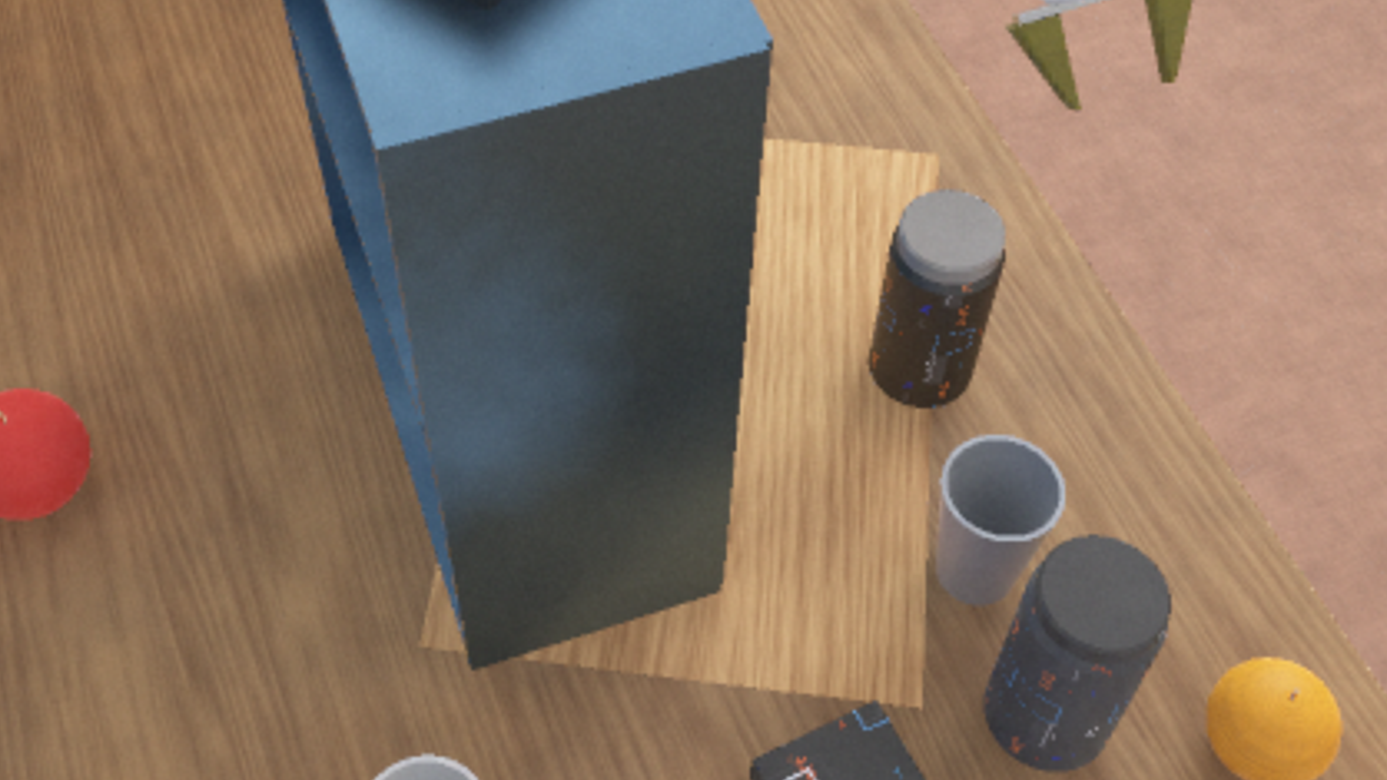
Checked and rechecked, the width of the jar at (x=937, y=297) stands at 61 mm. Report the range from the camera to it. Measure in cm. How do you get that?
Physical size = 6.1 cm, as given
Opposite edges: (883, 285), (986, 311)
Size in the image = √((986 − 883)² + (311 − 285)²) = 106 px
Focal length ≈ 1720 px
Distance = focal length × physical size ÷ size in the image = 1720 × 6.1 ÷ 106 = 99.0 cm
